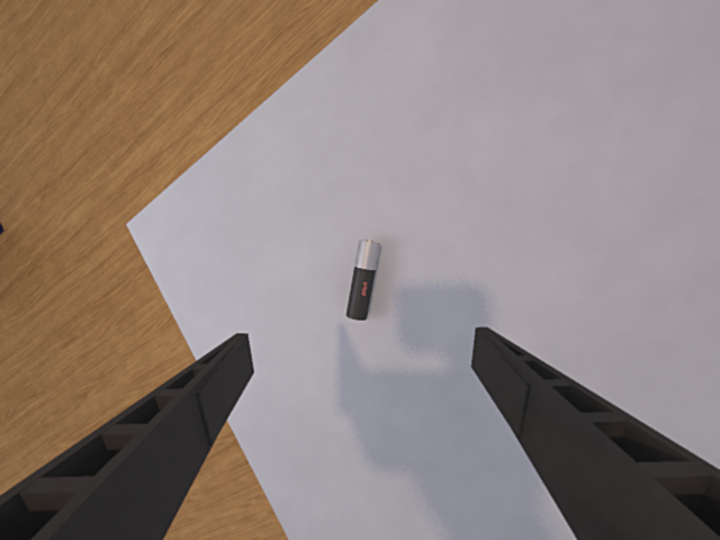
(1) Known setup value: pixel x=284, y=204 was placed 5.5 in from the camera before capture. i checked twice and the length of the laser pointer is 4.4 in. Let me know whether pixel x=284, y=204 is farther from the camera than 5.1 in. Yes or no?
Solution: Yes.
